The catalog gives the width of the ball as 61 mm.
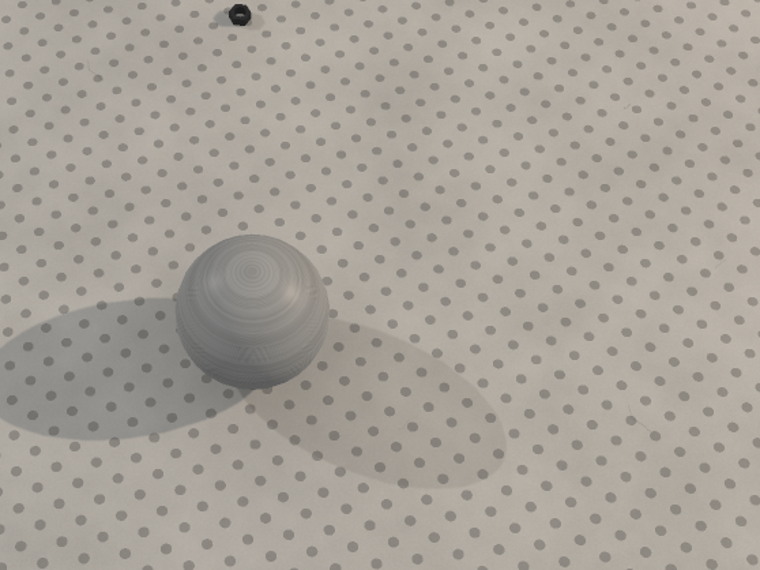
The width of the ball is 61 mm.
